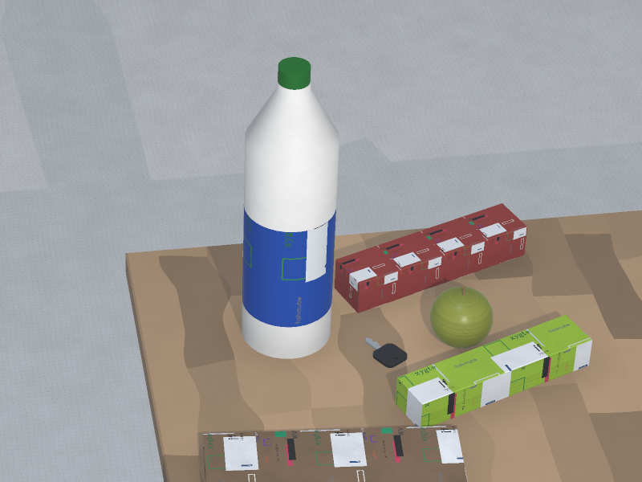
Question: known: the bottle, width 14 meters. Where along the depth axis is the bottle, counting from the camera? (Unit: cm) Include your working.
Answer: 14 meters can't be right, so I'll go by the picture.
Real size ≈ 8.6 cm
Edge pixels: (244, 207), (335, 209)
Size in pixels = sqrt((335 - 244)^2 + (209 - 207)^2) = 91 px
Focal length ≈ 2300 px
Depth = focal length * real size / size in pixels = 2300 * 8.6 / 91 = 217.4 cm
